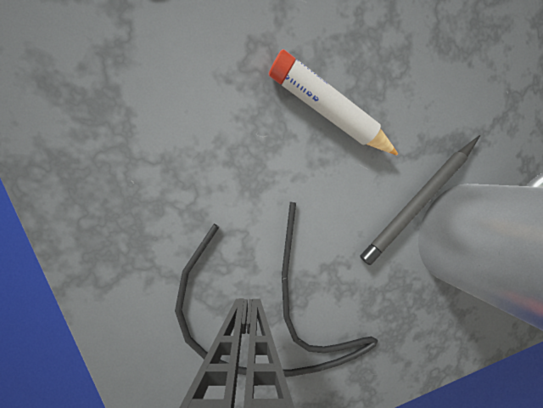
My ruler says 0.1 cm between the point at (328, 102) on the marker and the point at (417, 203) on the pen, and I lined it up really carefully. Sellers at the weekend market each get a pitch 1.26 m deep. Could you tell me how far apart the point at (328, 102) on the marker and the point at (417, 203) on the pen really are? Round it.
Roughly 0.1 m. The 0.1 cm figure must have the wrong number or unit.
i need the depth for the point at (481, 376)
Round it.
1.26 m
